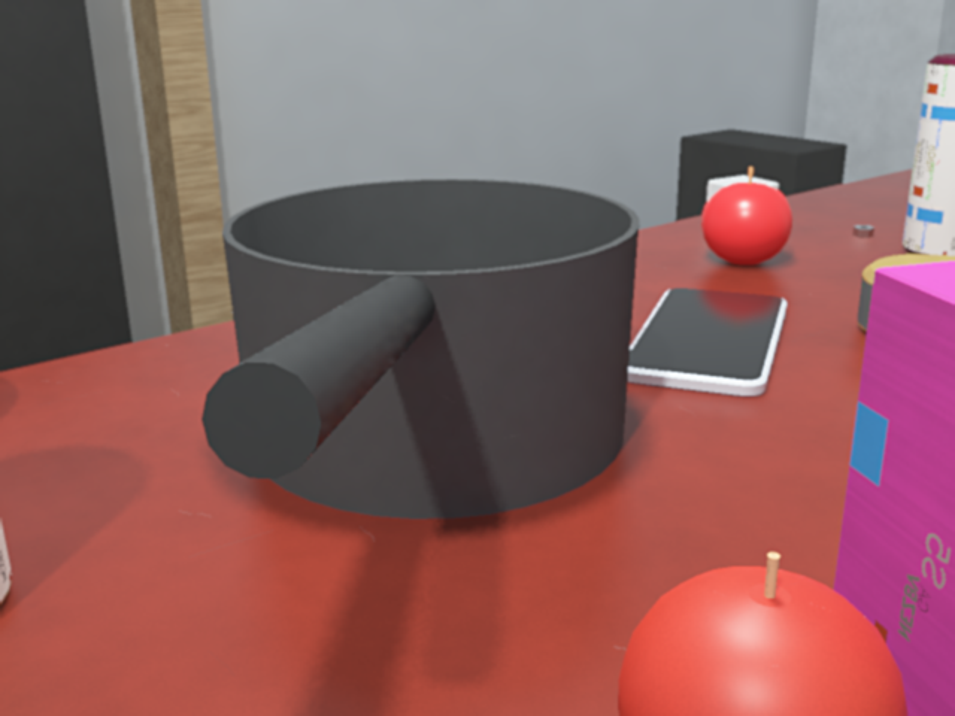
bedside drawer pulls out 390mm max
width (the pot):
156mm
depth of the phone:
534mm
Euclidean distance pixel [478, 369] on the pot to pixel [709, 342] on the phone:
211mm
